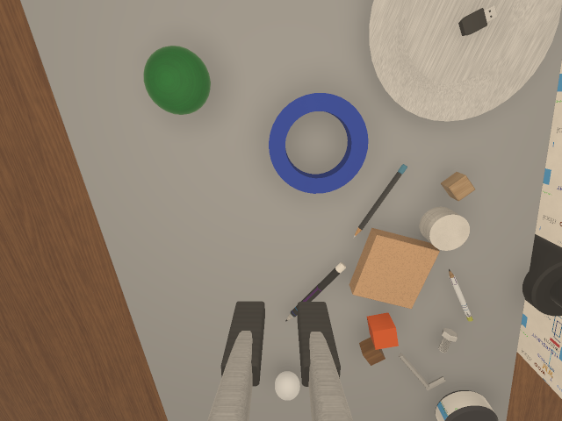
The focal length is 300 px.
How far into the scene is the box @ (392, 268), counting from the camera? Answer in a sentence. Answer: It's about 39.2 centimeters away.
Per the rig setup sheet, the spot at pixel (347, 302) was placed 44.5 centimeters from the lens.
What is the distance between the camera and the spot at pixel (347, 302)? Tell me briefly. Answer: 44.5 centimeters, going by the figure you gave.
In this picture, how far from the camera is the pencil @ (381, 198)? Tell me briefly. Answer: 38.5 centimeters from the camera.
